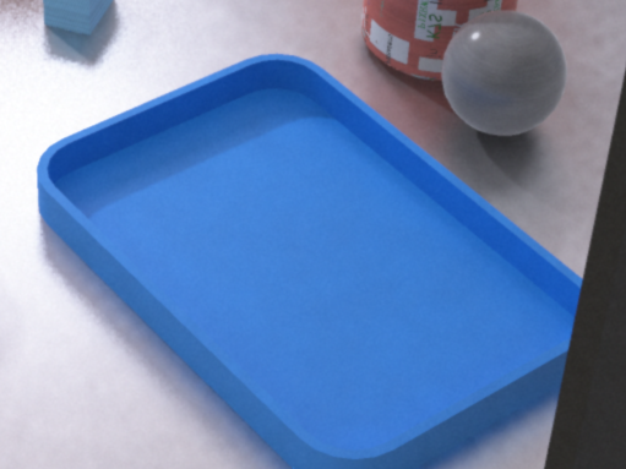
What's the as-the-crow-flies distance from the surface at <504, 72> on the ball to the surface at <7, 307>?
about 283 millimetres

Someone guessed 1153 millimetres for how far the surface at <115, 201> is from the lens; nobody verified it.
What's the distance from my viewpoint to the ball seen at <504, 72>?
about 1075 millimetres

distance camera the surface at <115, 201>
about 1058 millimetres

